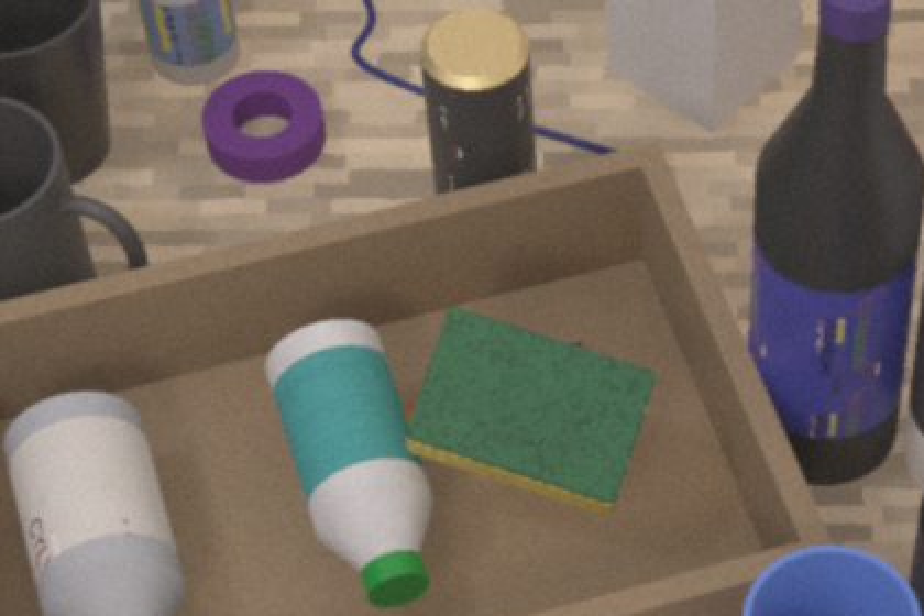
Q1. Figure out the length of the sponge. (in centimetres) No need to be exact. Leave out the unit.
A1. 10

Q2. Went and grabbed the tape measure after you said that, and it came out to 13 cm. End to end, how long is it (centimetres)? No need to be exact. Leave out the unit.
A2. 13

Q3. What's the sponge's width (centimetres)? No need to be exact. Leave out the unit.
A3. 9

